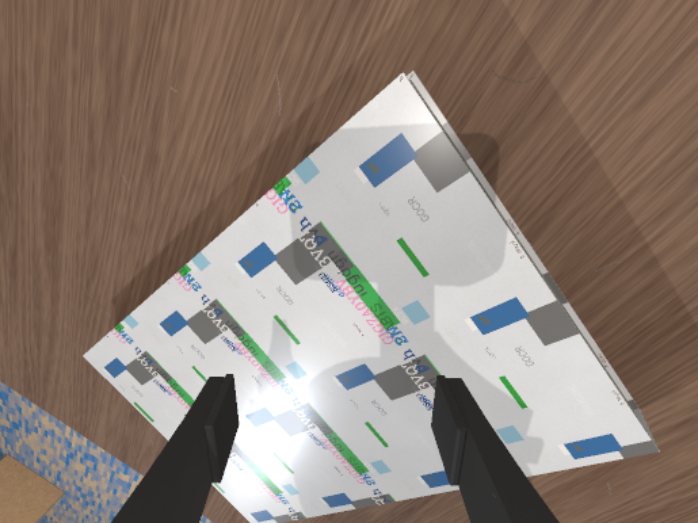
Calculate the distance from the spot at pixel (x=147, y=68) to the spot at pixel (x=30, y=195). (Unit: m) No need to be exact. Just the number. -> 0.11
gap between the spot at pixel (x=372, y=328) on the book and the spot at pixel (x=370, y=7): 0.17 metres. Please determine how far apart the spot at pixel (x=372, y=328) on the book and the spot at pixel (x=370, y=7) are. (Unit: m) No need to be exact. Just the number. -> 0.17
